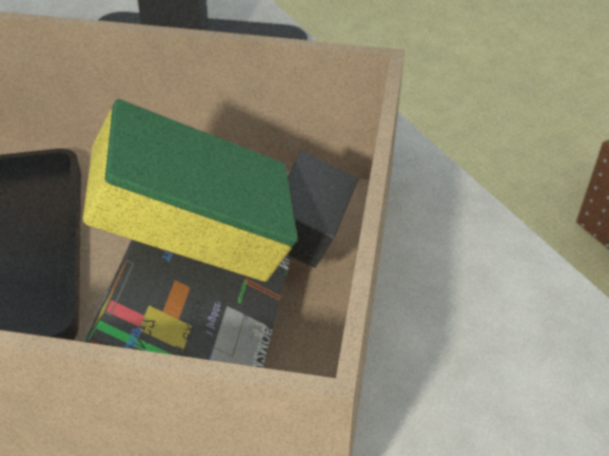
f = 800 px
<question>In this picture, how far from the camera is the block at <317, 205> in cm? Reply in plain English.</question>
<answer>The block at <317, 205> is at a depth of 50.3 cm.</answer>
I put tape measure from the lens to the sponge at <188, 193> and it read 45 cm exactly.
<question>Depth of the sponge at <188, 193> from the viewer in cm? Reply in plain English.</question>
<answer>The distance between the lens and the sponge at <188, 193> is 45 cm.</answer>
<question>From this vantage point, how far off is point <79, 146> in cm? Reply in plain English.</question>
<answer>Measured from the camera, point <79, 146> is 72.1 cm away.</answer>
